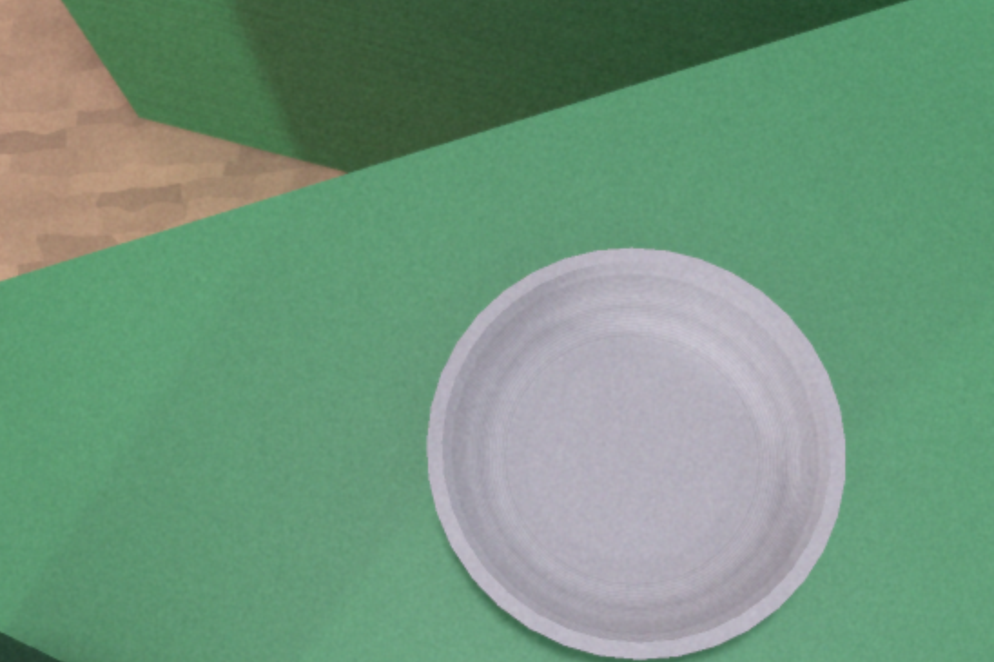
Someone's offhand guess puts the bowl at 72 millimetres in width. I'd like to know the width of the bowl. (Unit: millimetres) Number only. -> 81
